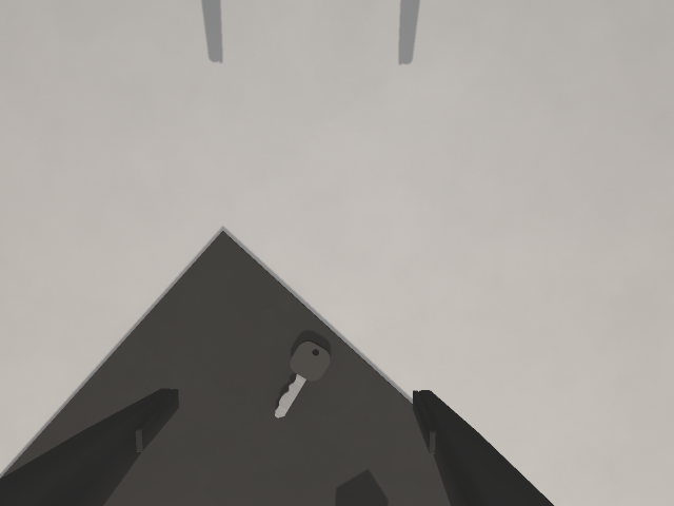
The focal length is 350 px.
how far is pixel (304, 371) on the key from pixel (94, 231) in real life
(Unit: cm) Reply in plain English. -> Between pixel (304, 371) on the key and pixel (94, 231), the distance is 15cm.
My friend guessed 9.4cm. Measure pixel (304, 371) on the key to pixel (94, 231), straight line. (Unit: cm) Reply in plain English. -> The direct distance between pixel (304, 371) on the key and pixel (94, 231) works out to 15cm.
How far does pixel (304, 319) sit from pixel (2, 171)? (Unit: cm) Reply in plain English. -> Measured point to point, pixel (2, 171) and pixel (304, 319) are 19.8cm apart.
